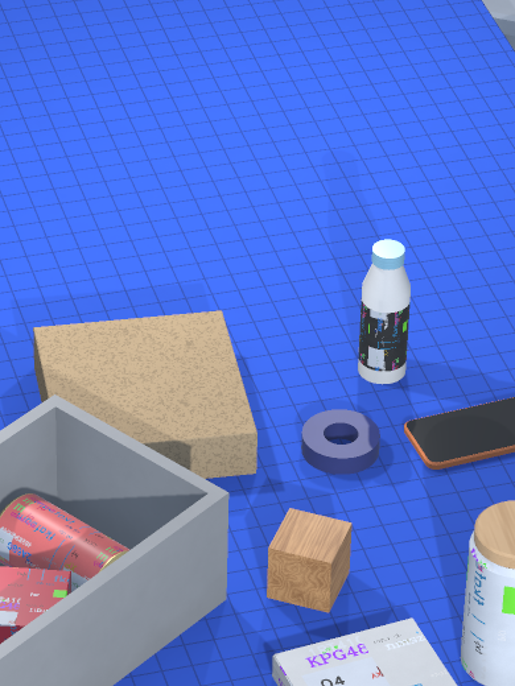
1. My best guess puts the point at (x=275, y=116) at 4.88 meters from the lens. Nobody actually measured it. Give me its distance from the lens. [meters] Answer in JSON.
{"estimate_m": 3.5}
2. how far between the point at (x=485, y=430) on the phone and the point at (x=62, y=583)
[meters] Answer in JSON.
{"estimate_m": 0.48}
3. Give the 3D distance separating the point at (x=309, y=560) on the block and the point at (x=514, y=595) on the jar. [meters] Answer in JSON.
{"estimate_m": 0.2}
